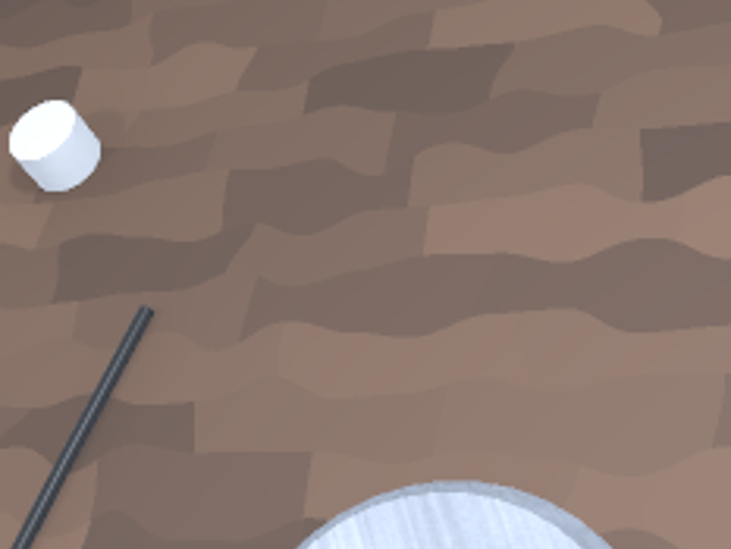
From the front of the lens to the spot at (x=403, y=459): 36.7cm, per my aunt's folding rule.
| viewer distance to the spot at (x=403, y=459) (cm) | 36.7 |
